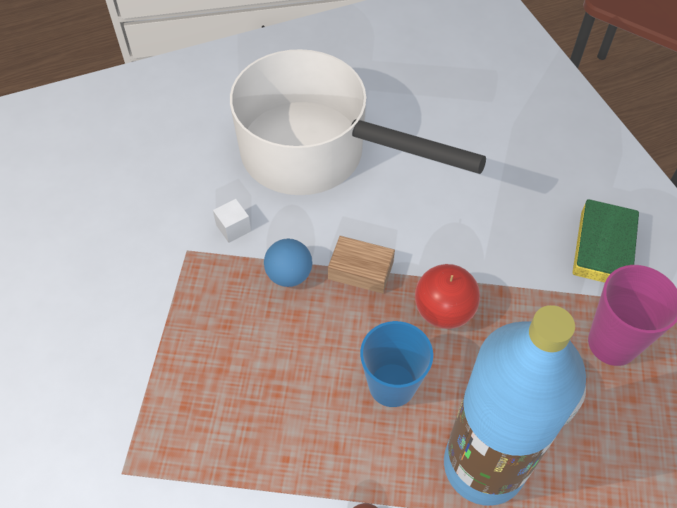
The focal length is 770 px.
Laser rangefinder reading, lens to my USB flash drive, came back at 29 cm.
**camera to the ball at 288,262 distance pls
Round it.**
about 88 cm

